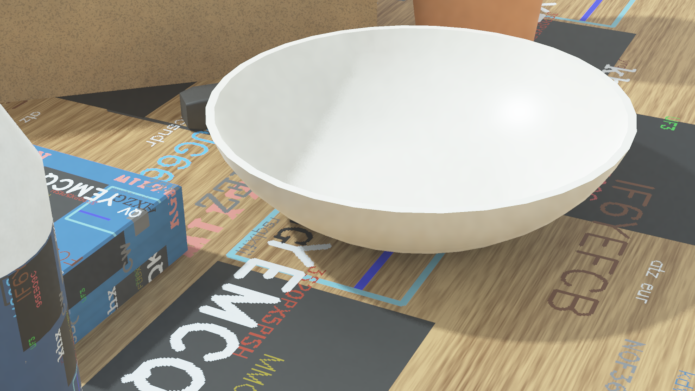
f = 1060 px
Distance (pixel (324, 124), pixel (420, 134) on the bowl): 40mm
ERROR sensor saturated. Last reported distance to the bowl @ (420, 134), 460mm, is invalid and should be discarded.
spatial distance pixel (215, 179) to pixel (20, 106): 116mm
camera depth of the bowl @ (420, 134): 437mm
